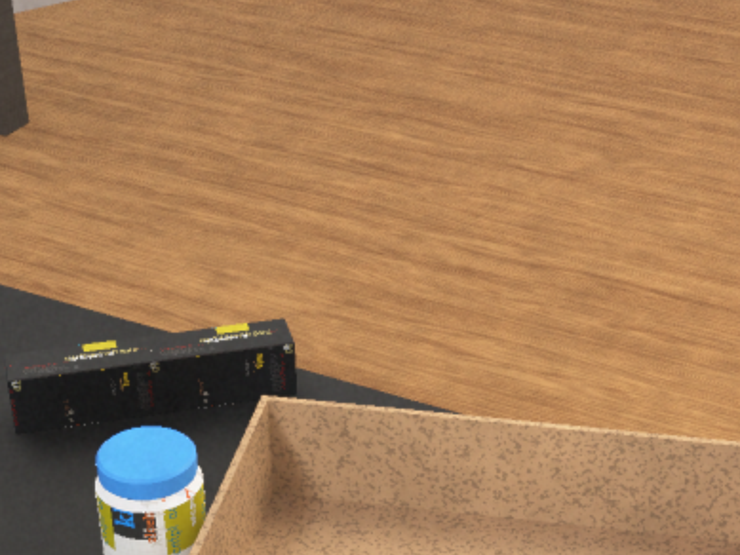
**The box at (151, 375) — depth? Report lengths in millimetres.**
1149 mm

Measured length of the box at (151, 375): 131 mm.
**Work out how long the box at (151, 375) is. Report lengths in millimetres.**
131 mm

